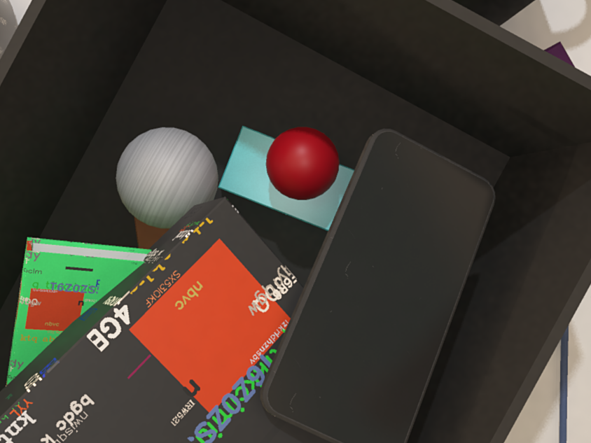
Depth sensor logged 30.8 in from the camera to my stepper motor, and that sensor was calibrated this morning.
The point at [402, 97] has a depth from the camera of 17.5 in.
